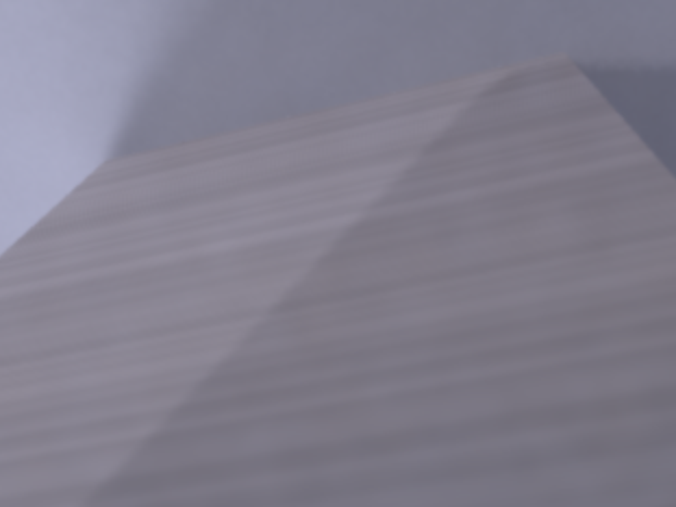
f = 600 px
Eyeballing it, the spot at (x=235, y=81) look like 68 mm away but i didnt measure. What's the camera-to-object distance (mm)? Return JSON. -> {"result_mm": 67}
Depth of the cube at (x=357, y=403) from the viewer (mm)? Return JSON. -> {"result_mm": 27}
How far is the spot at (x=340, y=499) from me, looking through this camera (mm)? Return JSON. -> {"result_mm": 23}
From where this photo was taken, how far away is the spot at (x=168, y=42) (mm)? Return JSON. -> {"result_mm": 66}
